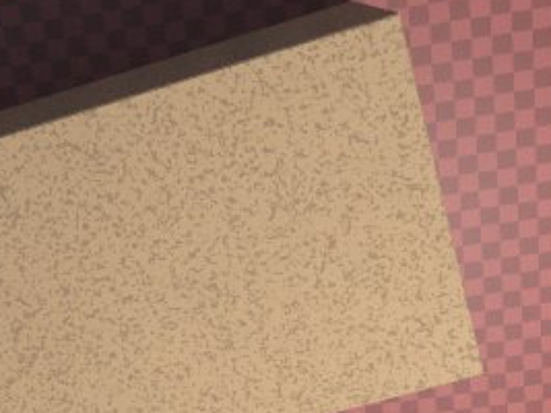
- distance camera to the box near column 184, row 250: 28.3 centimeters.
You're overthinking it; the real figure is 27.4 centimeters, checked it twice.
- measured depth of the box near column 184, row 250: 27.4 centimeters.
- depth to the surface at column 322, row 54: 25.6 centimeters.
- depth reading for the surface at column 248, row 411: 29.9 centimeters.
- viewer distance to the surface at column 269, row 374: 29.5 centimeters.
